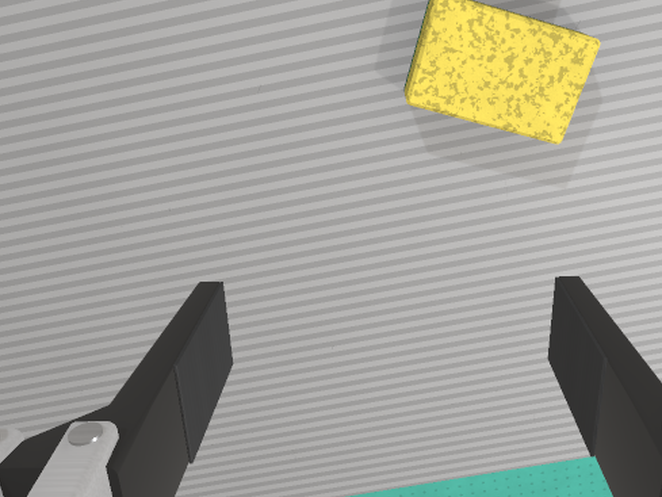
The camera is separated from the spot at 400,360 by 0.44 m.
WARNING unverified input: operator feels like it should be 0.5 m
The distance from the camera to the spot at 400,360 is 0.44 m.
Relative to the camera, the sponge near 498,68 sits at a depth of 0.32 m.
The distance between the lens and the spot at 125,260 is 0.42 m.
